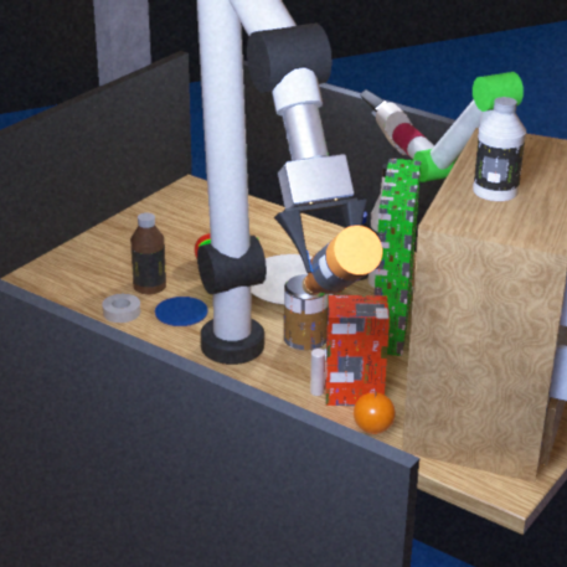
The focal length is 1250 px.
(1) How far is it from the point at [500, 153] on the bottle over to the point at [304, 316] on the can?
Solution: 1.6 feet
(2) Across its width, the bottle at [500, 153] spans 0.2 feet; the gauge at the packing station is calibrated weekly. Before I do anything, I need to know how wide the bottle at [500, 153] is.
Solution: 0.2 feet
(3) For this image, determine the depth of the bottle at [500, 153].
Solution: 5.6 feet
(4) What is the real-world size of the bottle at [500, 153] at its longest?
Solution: 0.5 feet
